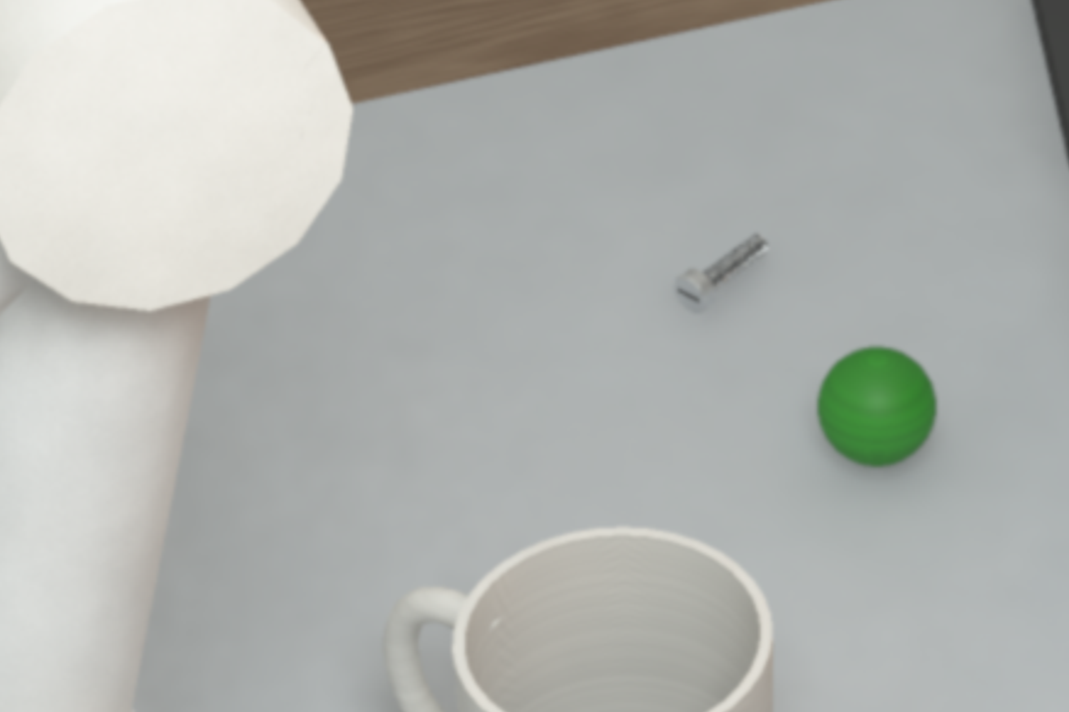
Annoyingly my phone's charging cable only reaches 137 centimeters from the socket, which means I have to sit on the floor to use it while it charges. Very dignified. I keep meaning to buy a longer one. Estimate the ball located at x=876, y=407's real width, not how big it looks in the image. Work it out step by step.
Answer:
Distance: about 103.3 cm
Edges: (818, 407), (935, 407)
Apparent size = 935 - 818 = 117 px
Focal length: about 3160 px
Physical size = distance * apparent size / focal length = 103.3 * 117 / 3160 = 3.8 cm
